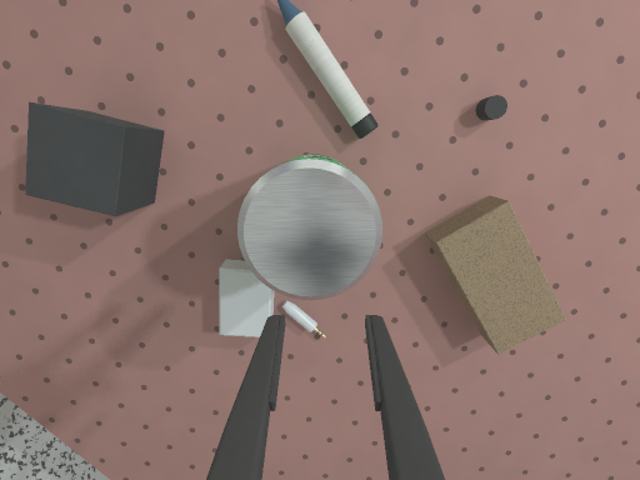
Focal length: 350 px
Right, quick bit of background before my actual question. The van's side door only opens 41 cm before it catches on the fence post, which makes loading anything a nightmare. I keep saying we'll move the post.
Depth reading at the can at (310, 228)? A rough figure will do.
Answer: 17 cm.
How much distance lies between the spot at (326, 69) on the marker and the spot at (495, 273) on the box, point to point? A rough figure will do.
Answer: 19 cm.
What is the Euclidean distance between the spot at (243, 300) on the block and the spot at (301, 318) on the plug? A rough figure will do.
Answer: 5 cm.
